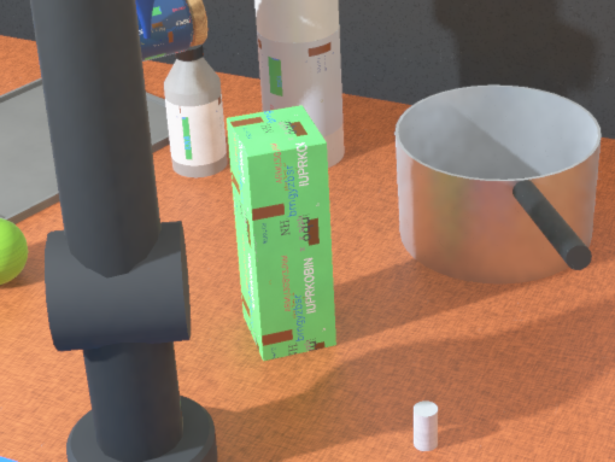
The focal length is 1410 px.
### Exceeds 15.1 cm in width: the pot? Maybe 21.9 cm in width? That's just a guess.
Yes.

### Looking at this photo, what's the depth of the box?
119.1 cm.

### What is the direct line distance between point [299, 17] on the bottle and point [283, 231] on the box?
33.5 cm.

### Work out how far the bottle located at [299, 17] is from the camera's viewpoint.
145.3 cm.

